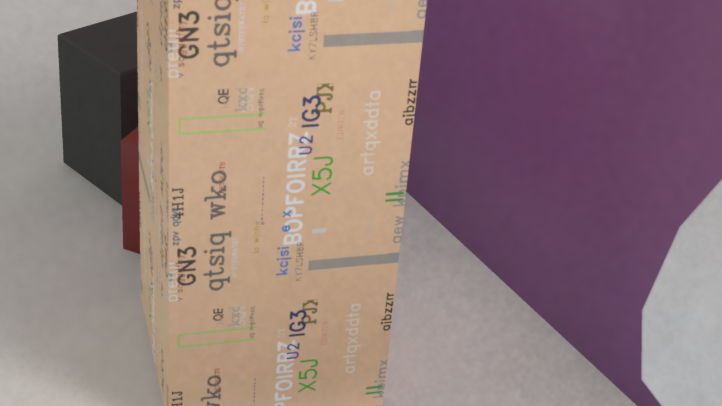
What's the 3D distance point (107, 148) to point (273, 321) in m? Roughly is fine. Around 0.14 meters
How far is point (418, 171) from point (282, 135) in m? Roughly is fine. Around 0.17 meters
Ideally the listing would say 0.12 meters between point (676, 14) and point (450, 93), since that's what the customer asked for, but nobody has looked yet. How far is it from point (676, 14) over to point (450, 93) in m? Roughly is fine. Around 0.13 meters
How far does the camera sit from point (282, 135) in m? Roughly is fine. Around 0.37 meters
